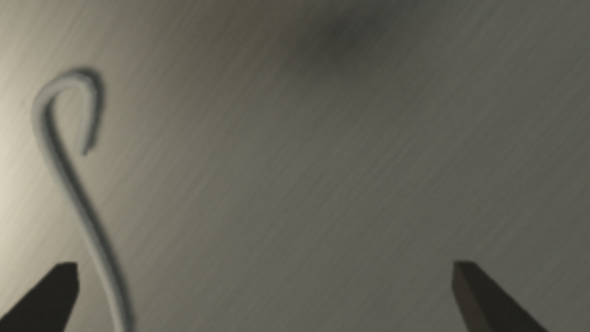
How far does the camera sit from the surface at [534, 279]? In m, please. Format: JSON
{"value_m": 0.207}
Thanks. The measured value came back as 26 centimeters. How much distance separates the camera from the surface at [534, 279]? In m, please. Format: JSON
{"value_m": 0.26}
